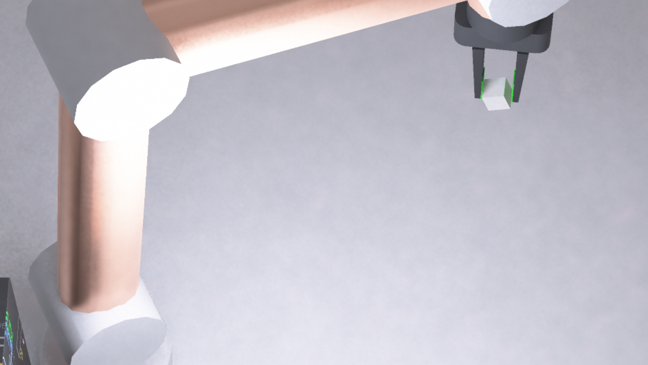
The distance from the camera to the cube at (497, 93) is 2.25 metres.
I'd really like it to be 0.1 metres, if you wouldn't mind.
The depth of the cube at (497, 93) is 2.25 metres.
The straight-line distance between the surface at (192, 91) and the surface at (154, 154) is 0.1 metres.
